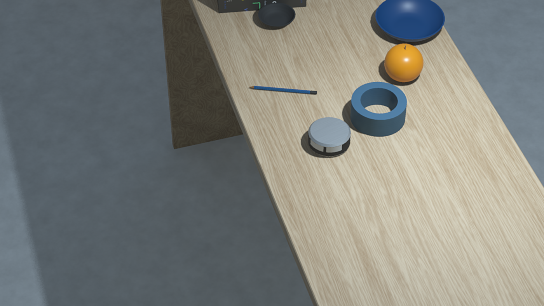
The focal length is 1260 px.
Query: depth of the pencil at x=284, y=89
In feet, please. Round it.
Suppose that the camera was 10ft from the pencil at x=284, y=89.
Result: 10ft
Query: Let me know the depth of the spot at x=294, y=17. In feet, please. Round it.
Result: 11ft
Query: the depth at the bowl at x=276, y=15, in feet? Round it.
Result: 11ft
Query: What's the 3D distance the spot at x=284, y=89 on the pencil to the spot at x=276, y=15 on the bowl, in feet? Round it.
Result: 1ft
